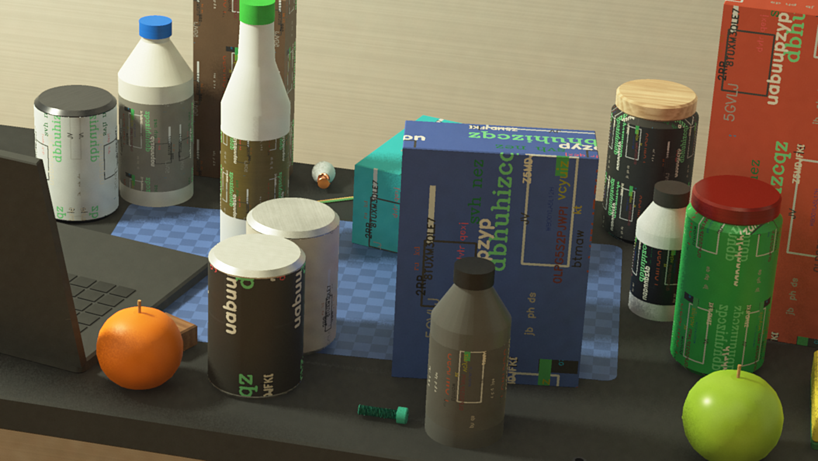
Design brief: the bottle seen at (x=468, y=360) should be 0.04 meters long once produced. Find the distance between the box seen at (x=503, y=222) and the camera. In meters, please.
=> 1.49 meters
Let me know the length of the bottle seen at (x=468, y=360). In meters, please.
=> 0.14 meters
